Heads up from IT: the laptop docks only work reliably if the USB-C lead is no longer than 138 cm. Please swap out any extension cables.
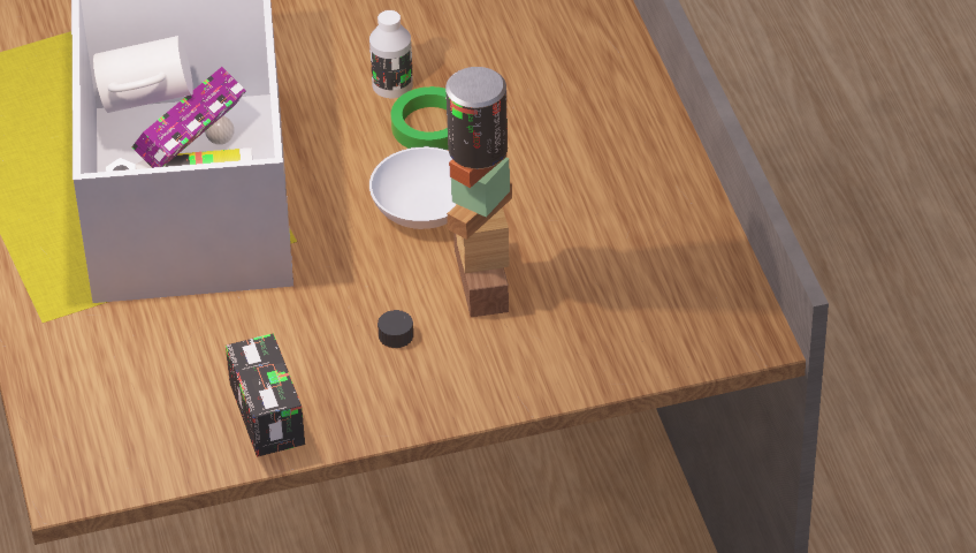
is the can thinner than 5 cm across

Nope

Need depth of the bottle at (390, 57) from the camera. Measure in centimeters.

423 cm

